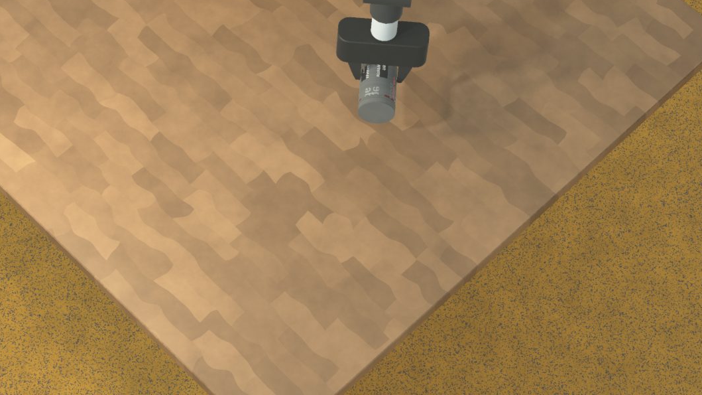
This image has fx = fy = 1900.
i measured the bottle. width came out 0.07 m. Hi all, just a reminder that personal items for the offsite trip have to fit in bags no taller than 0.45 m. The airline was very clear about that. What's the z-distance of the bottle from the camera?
3.71 m.
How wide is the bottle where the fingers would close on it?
0.07 m.
